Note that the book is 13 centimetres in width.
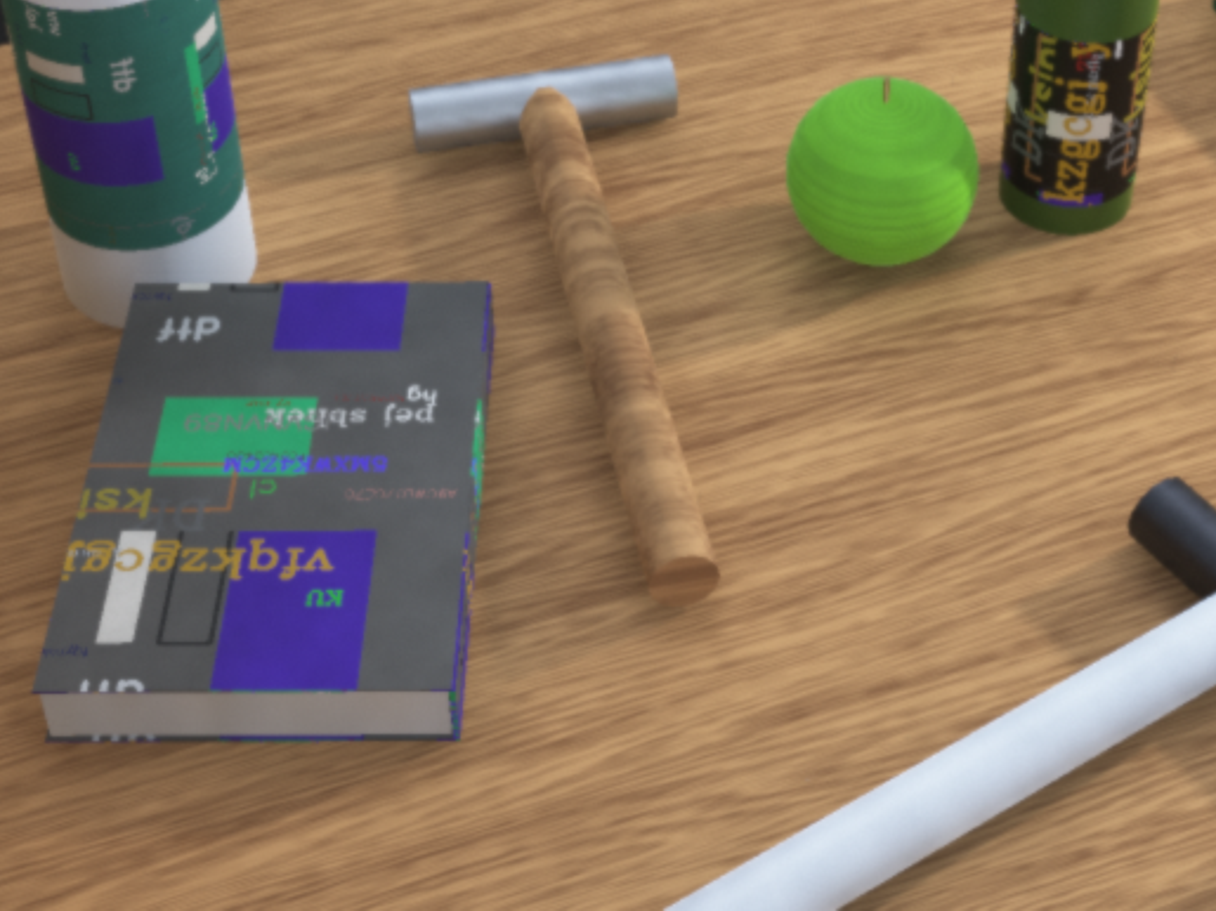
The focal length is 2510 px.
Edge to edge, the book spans 13 centimetres.
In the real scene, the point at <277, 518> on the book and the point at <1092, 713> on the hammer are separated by 26.6 centimetres, point to point.
